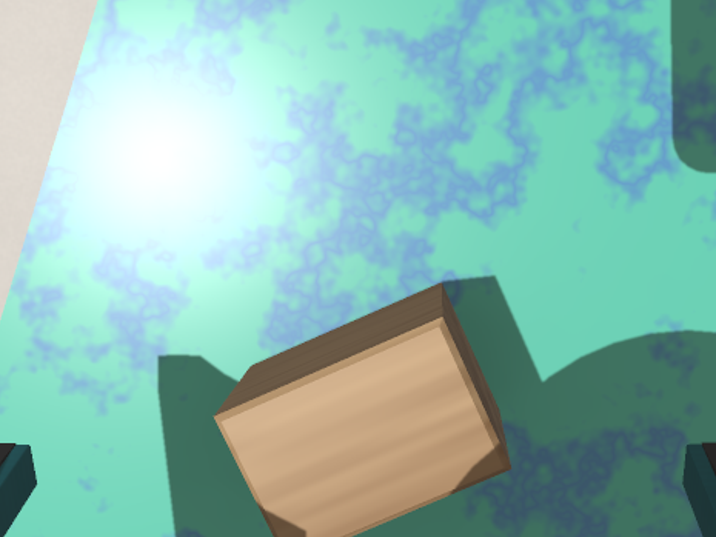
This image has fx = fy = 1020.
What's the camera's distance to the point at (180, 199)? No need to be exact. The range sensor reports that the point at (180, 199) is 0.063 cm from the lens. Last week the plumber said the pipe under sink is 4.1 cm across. About 16 cm, going by the photo. Is 0.063 cm a typo?
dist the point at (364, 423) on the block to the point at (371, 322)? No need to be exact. 2 cm
